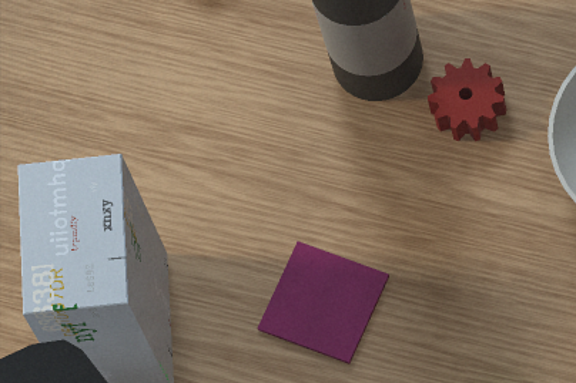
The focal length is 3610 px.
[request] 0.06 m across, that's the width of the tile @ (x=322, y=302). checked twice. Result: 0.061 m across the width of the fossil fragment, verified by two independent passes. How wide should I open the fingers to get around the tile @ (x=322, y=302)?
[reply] 0.06 m
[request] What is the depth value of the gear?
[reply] ~2.16 m
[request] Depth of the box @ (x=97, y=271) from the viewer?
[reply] ~2 m
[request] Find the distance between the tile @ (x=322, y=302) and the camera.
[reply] ~2.14 m
